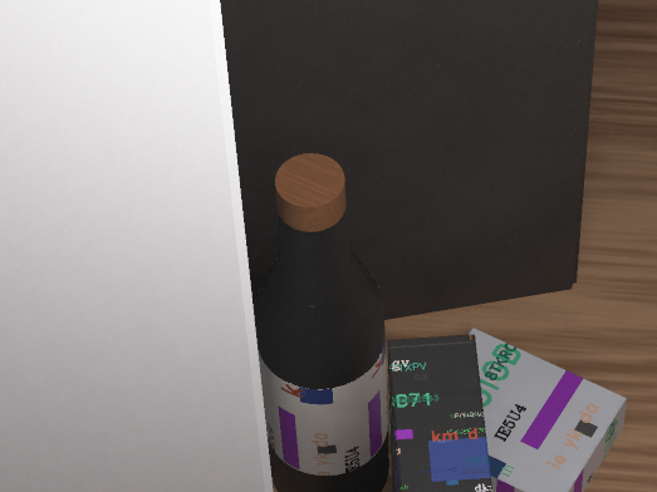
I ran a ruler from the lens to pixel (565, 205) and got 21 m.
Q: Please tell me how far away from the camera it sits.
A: About 1.181 m, going by the photo. Is 21 m a typo?
